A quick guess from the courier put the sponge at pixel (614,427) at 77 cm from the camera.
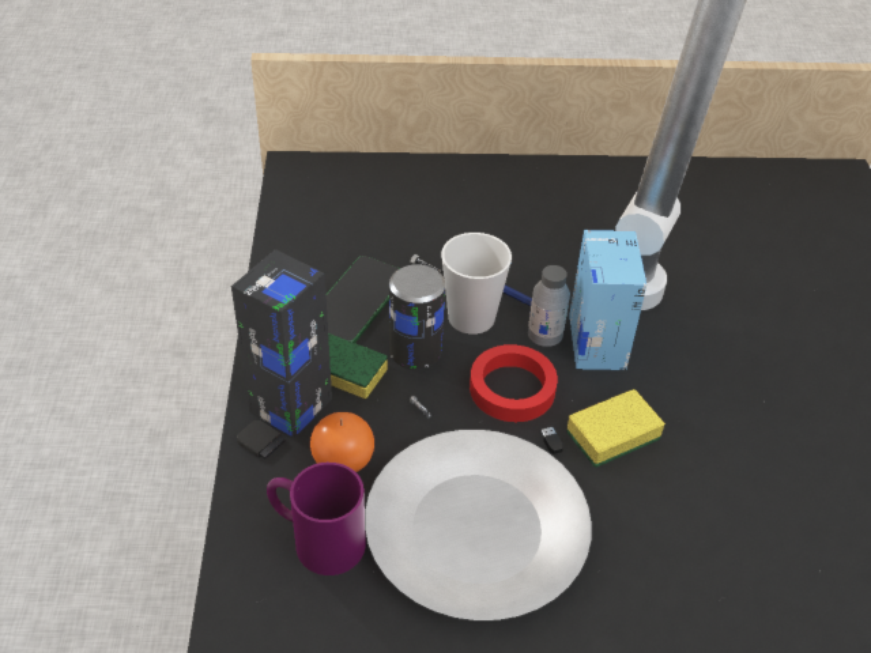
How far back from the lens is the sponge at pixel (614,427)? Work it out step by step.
True span ~ 6.5 cm
Edge pixels: (604, 402), (626, 453)
Span in pixels = sqrt((626 - 604)**2 + (453 - 402)**2) = 56 px
Focal length ~ 1020 px
Distance from the camera = focal length * true span / span in pixels = 1020 * 6.5 / 56 = 118.4 cm
